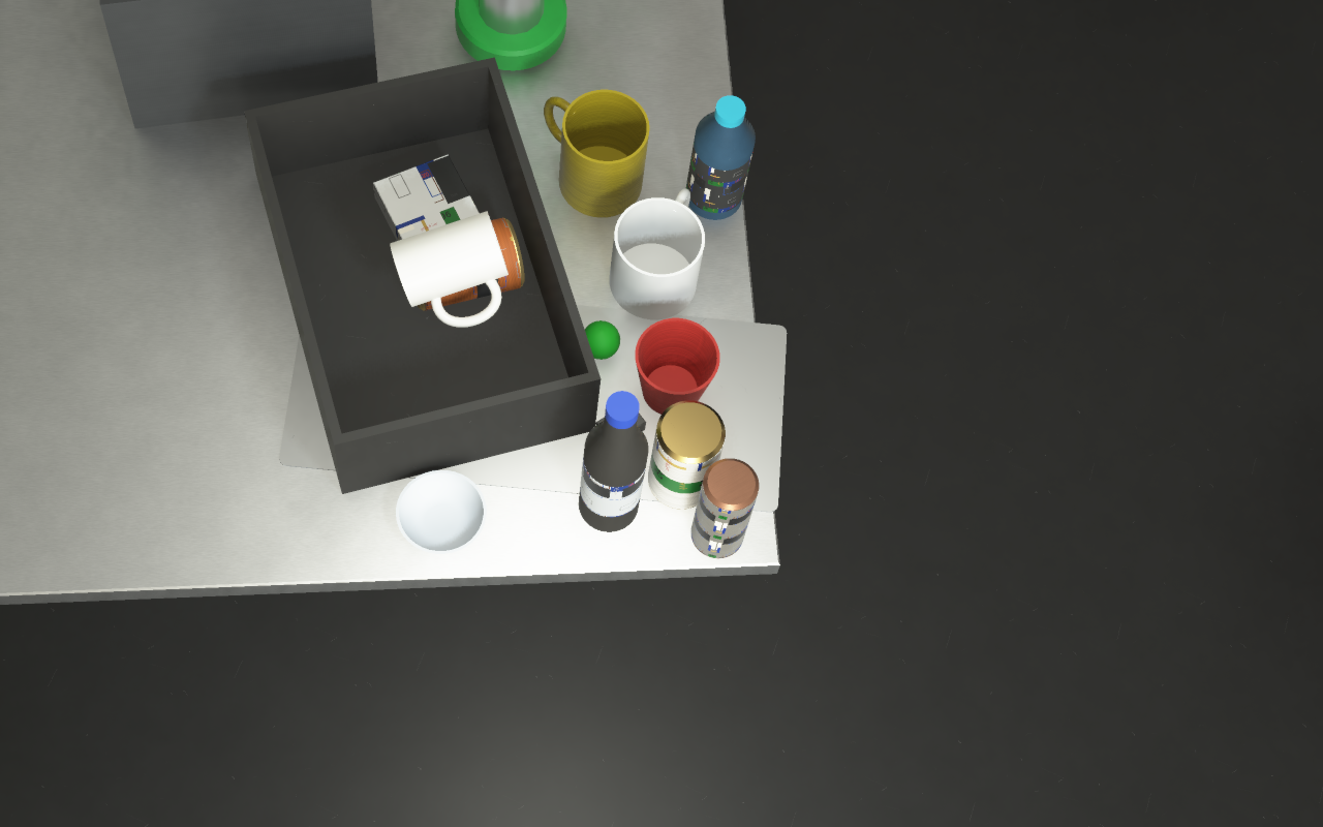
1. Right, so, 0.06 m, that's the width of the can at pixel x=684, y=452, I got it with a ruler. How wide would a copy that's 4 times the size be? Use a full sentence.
It works out to 0.24 m.
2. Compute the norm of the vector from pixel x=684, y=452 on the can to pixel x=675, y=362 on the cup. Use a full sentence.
Pixel x=684, y=452 on the can and pixel x=675, y=362 on the cup are 0.18 m apart.
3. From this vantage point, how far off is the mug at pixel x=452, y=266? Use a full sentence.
The camera depth at the mug at pixel x=452, y=266 is 1.94 m.
